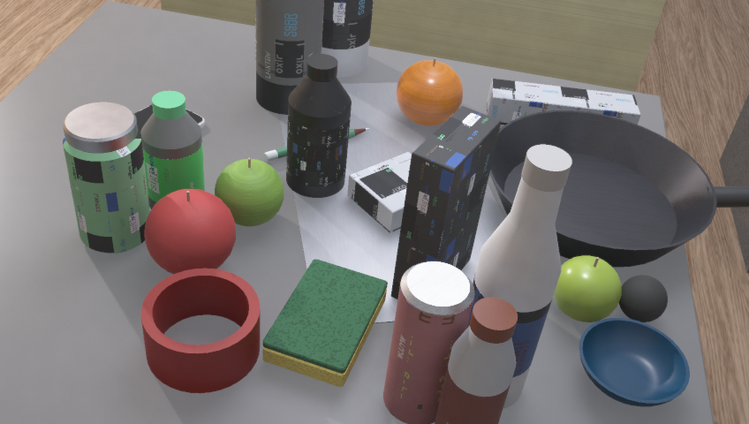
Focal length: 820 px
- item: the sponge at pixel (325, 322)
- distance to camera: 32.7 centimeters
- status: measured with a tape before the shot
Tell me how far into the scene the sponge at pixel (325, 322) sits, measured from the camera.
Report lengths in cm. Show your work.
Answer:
Distance from the camera = 32.7 cm (your figure)
No estimate is needed, so the answer is 32.7 cm.
